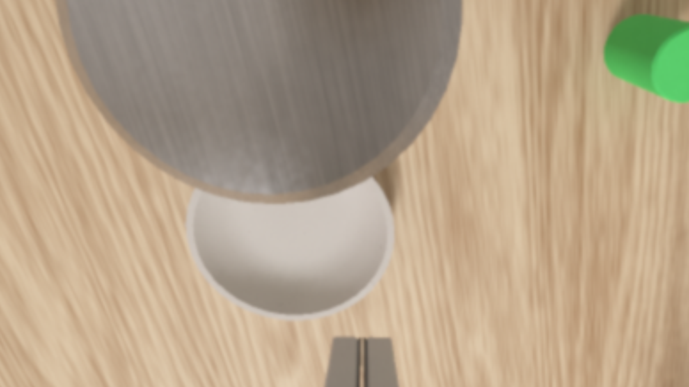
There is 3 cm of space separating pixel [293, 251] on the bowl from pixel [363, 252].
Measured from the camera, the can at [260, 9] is 7 cm away.
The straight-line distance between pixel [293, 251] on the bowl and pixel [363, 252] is 3 cm.
